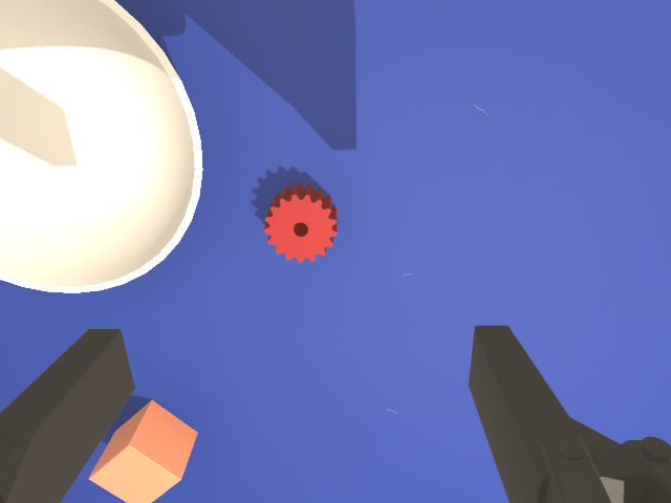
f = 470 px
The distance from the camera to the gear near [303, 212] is 198 millimeters.
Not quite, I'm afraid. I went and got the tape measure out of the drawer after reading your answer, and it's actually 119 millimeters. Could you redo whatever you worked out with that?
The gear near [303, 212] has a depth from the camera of 119 millimeters.
